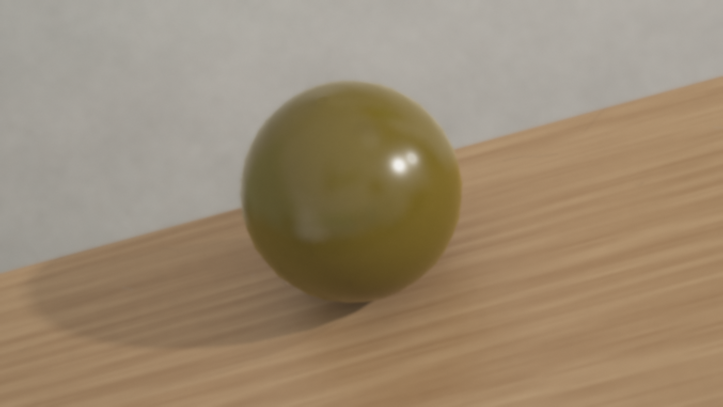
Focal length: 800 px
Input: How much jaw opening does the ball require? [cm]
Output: 5.4
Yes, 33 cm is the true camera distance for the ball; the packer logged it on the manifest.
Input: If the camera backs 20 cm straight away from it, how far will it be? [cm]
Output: 53
